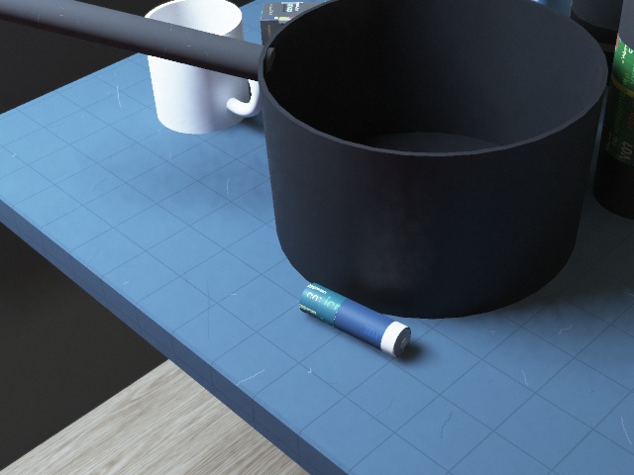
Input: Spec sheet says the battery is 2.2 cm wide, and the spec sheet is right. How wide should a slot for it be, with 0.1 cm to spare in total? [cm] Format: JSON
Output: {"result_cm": 2.3}
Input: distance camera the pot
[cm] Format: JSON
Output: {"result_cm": 86.5}
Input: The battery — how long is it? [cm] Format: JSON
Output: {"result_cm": 8.5}
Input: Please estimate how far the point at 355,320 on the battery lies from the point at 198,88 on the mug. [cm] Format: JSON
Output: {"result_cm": 30.6}
